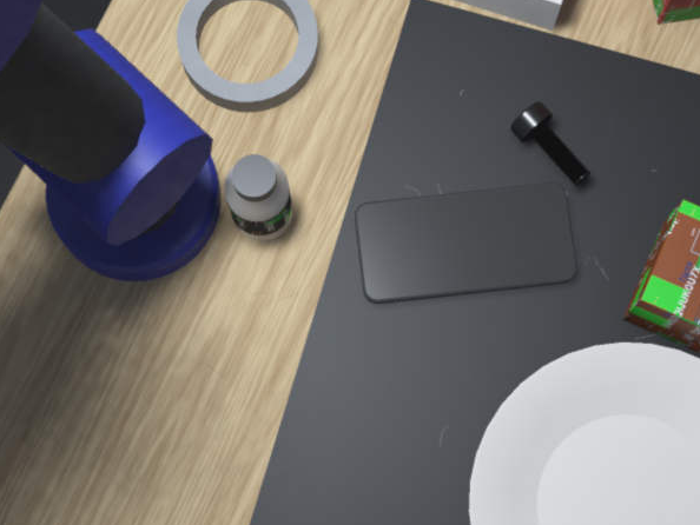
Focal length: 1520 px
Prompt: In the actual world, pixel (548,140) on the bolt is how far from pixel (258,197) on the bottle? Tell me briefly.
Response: Around 22.6 cm.

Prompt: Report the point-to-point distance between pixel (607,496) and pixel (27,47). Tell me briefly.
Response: ~55.1 cm

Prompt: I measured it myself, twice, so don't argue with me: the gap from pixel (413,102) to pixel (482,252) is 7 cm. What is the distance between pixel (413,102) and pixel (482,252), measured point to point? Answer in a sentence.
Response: I get 7 cm.

